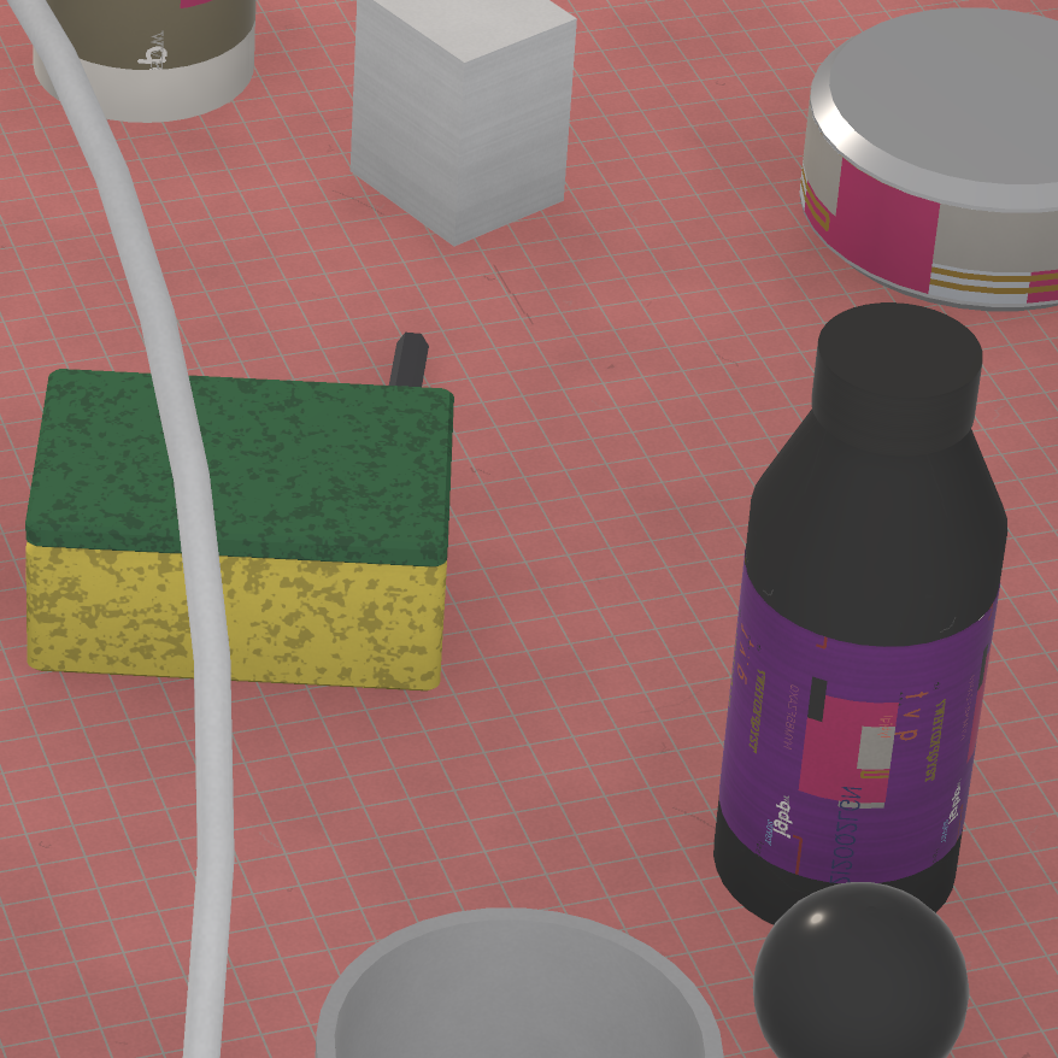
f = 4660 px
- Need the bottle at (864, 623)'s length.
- approximately 0.116m
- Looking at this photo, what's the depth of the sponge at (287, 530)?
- approximately 0.936m
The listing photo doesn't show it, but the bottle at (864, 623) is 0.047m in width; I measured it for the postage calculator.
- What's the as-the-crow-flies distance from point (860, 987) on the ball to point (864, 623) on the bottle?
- approximately 0.066m
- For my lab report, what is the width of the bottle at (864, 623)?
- 0.047m
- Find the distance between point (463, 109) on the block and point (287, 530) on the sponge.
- approximately 0.165m
